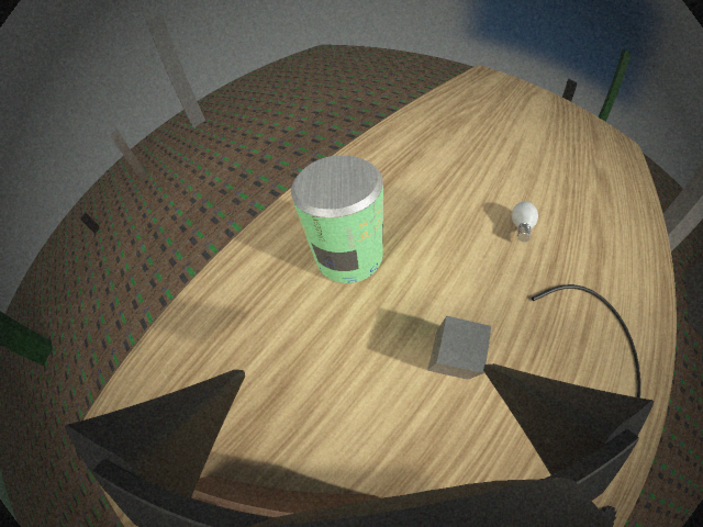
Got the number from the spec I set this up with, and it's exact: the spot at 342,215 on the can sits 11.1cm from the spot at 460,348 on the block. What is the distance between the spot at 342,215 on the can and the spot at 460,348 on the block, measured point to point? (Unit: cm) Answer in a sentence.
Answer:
Going straight from the spot at 342,215 on the can to the spot at 460,348 on the block covers 11.1cm.
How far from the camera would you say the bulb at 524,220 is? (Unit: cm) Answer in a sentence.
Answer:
The bulb at 524,220 sits 21.4cm from the camera.
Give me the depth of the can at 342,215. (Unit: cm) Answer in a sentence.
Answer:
The scene depth at the can at 342,215 is 14.8cm.
